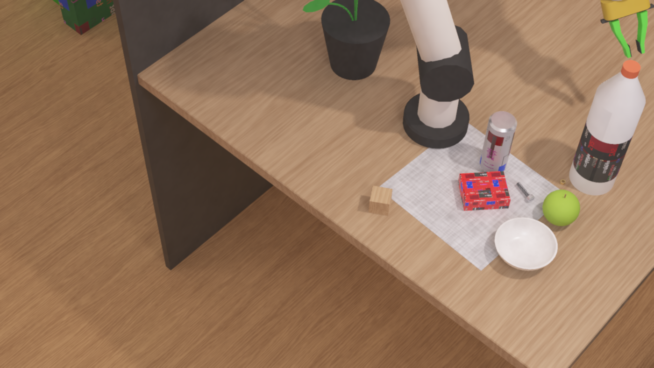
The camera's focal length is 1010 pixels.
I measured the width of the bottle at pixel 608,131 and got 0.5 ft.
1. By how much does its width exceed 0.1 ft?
0.4 ft
